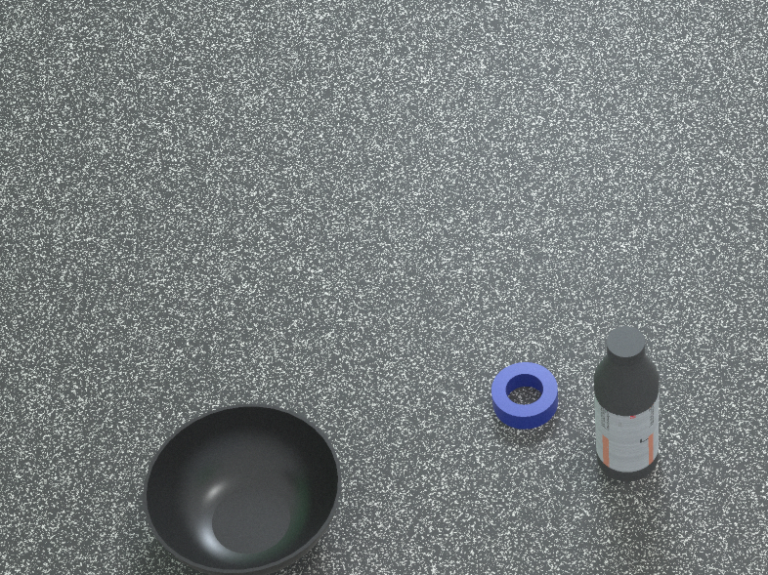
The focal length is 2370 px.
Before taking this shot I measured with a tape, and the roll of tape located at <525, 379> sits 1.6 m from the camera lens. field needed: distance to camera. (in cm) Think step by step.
Depth = 160.0 cm, as given
So the depth is 160.0 cm.
